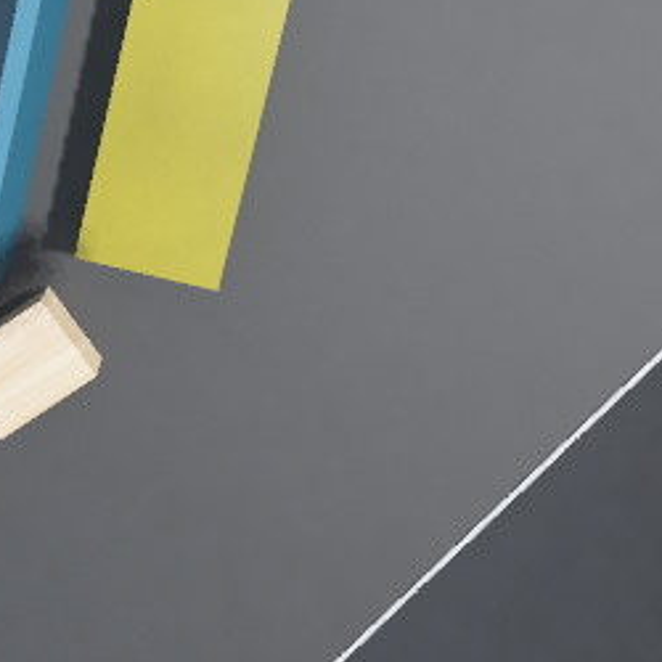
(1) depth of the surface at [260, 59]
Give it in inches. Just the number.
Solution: 12.7
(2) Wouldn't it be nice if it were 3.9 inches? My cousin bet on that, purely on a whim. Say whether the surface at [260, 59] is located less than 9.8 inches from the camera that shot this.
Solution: Nope
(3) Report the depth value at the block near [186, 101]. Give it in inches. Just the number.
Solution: 12.7
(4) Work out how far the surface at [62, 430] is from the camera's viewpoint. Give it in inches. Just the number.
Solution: 14.9
